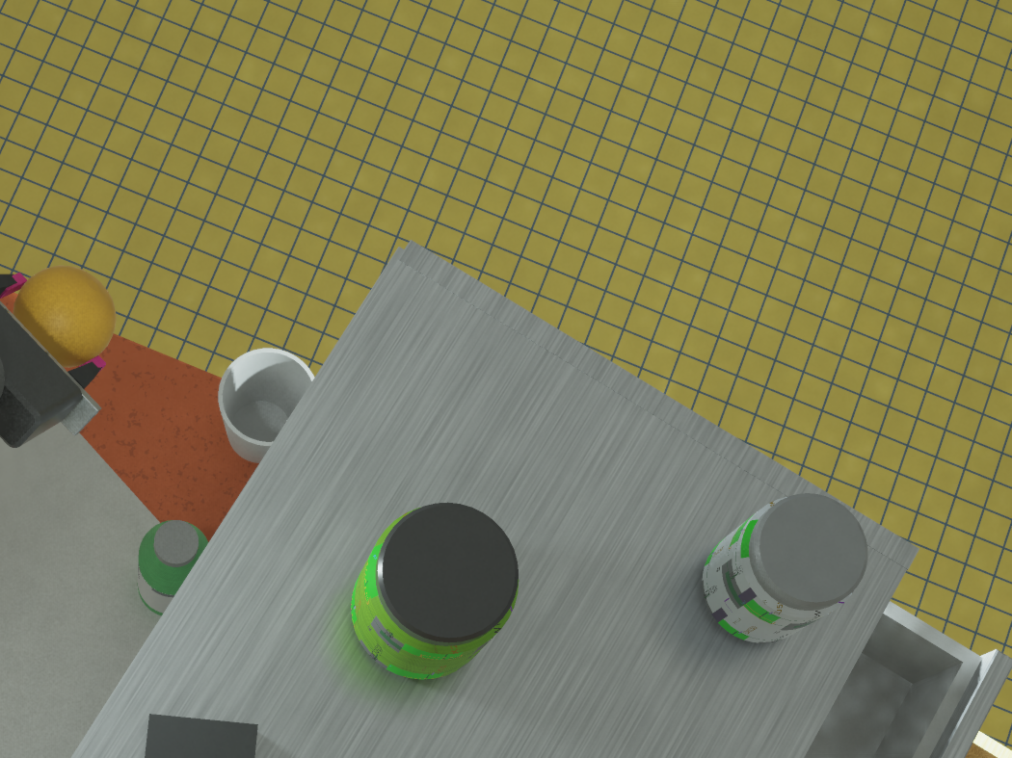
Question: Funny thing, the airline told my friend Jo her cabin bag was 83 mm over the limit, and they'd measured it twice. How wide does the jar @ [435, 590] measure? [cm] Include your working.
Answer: Depth ≈ 115.2 cm
Endpoints: (379, 538), (487, 641)
Span in the image = √((487 − 379)² + (641 − 538)²) = 149 px
Focal length ≈ 2410 px
True span = depth × span in the image ÷ focal length = 115.2 × 149 ÷ 2410 = 7.1 cm
